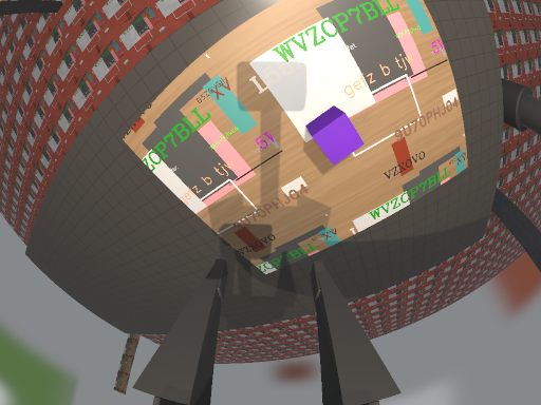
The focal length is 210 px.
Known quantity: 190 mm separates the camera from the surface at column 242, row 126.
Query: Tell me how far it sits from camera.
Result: 190 mm.
